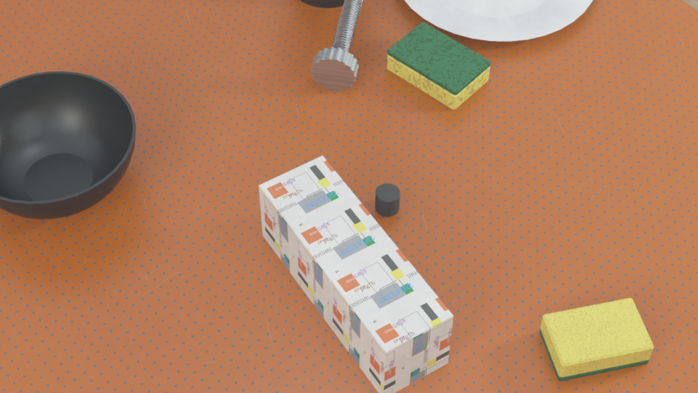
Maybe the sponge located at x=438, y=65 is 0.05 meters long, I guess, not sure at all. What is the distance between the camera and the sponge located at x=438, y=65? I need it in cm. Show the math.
Actual span: about 9.9 cm
Endpoints: (399, 40), (477, 89)
Apparent span = sqrt((477 - 399)^2 + (89 - 40)^2) = 92 px
Focal length: about 1250 px
Distance from the camera = focal length * actual span / apparent span = 1250 * 9.9 / 92 = 134.5 cm
